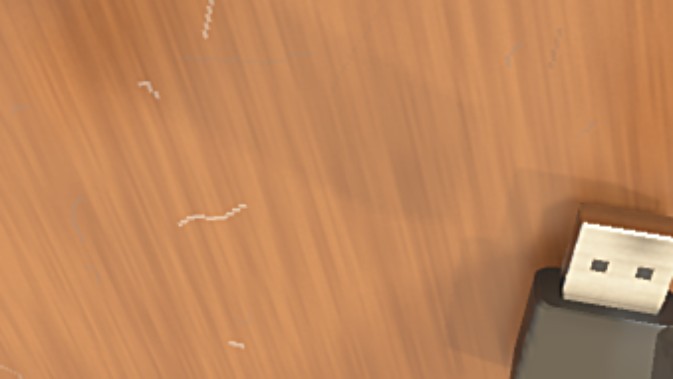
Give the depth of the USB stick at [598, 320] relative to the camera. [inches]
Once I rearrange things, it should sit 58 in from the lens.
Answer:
5.2 in.
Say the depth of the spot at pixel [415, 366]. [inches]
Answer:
6 in.
